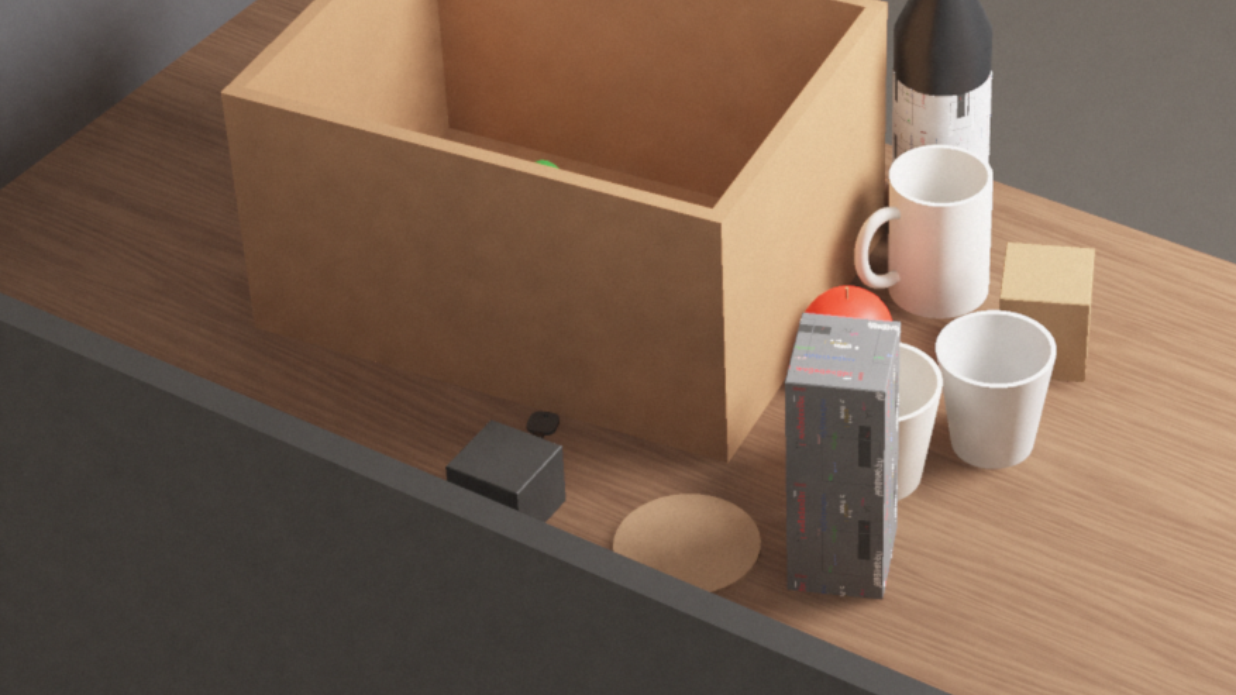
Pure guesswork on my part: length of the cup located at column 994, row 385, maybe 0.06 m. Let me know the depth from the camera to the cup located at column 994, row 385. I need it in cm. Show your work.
Actual size ≈ 11.4 cm
Edges: (995, 312), (995, 468)
Size in pixels = 468 − 312 = 156 px
Focal length ≈ 3130 px
Distance from the camera = focal length × actual size / size in pixels = 3130 × 11.4 / 156 = 228.7 cm
